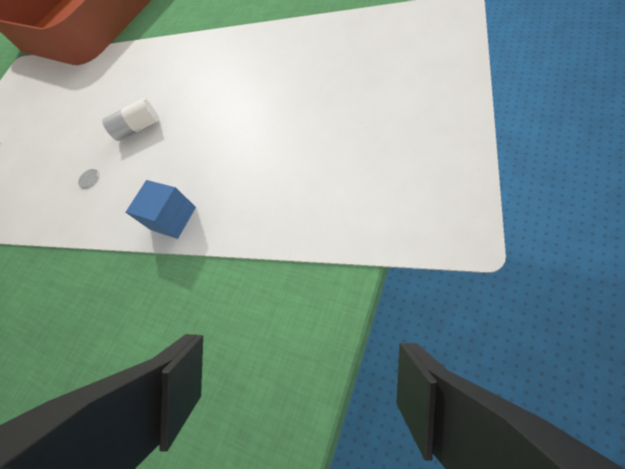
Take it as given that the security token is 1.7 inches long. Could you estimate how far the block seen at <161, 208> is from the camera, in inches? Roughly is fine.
~11 inches
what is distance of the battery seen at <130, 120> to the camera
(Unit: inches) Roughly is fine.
~15 inches
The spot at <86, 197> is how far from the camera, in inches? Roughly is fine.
~14 inches
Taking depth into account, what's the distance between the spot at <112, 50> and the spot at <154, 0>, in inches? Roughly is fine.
~4 inches
